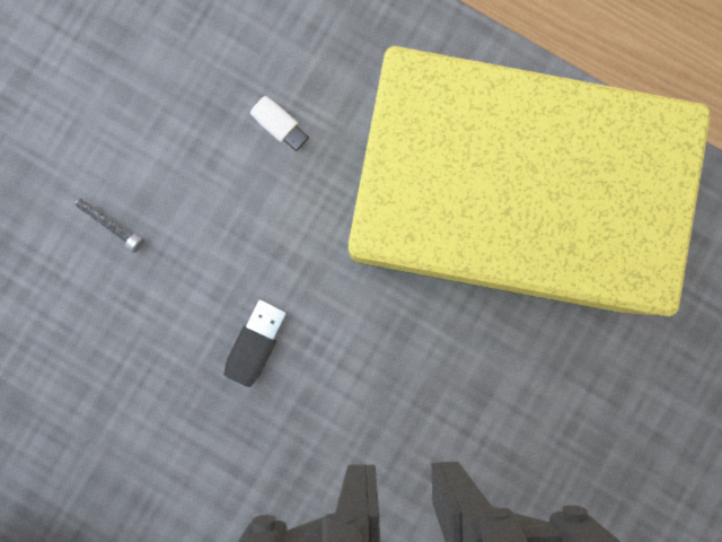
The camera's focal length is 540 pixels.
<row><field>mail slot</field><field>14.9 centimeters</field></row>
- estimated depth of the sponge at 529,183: 18.1 centimeters.
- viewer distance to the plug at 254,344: 21.1 centimeters.
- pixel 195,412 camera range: 21.8 centimeters.
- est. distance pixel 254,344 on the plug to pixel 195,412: 3.9 centimeters.
